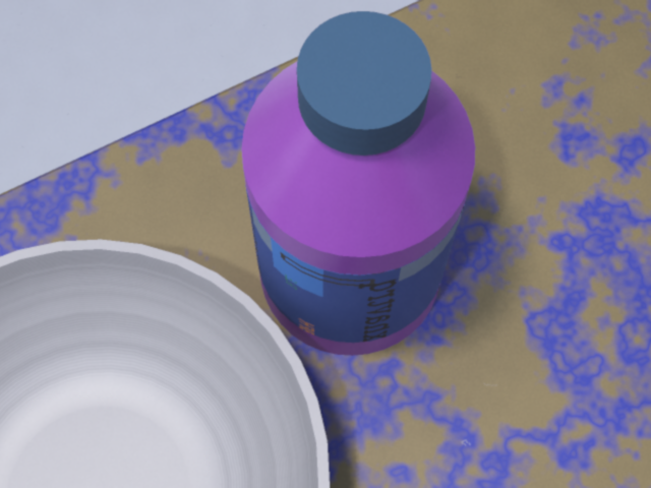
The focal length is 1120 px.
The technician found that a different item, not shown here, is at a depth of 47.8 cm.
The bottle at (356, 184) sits 26.2 cm from the camera.
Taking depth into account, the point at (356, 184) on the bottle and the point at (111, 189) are 14.2 cm apart.
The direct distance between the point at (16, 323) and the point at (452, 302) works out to 13.7 cm.
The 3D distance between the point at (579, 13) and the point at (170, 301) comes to 18.4 cm.
